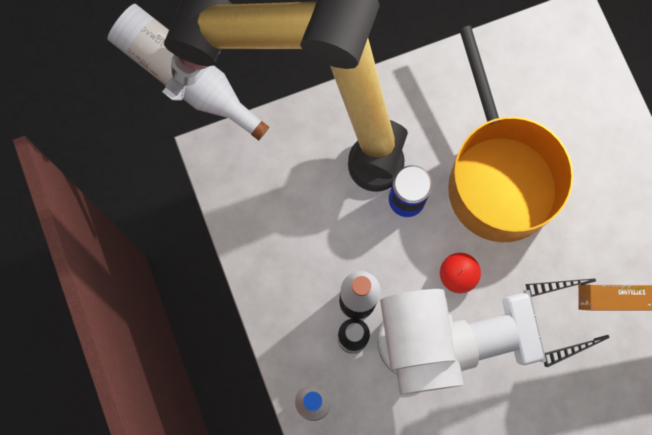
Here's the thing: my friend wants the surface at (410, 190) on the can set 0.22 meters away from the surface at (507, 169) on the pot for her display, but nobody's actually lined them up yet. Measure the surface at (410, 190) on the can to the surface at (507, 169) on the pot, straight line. approximately 0.23 meters
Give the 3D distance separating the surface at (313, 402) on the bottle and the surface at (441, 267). approximately 0.34 meters
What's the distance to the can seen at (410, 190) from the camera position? approximately 1.7 meters
